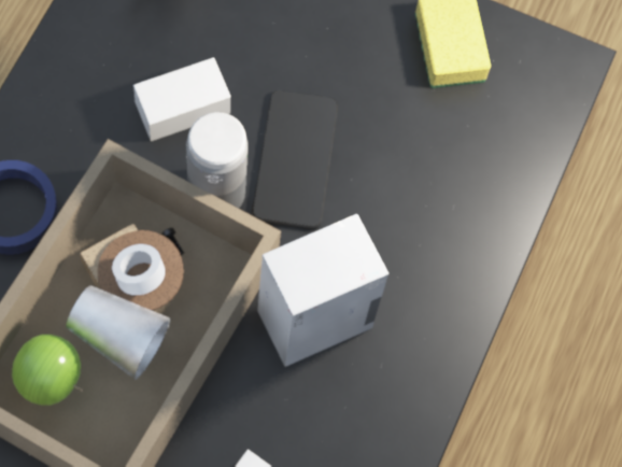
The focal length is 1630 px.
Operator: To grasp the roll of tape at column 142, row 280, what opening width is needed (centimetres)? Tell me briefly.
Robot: 5 cm or so.
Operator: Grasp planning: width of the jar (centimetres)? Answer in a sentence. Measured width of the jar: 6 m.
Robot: Roughly 6 cm. The 6 m figure must have the wrong number or unit.
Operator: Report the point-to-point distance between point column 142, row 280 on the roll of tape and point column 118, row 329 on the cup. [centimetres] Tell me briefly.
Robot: Somewhere around 6 cm.
